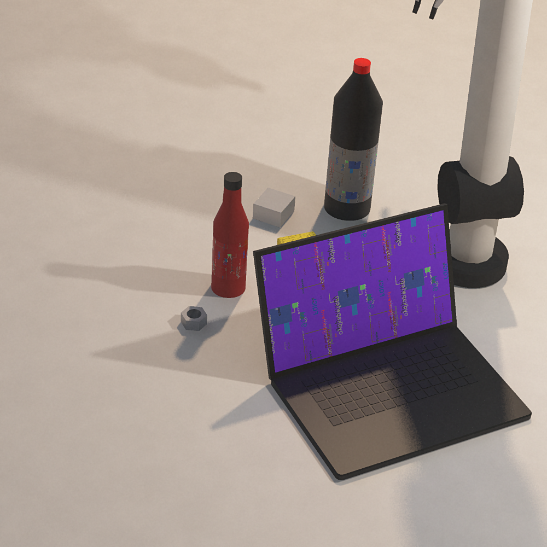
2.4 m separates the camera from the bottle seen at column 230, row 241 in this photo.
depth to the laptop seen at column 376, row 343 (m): 2.37
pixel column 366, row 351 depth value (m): 2.36
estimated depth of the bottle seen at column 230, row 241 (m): 2.4
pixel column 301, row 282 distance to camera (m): 2.28
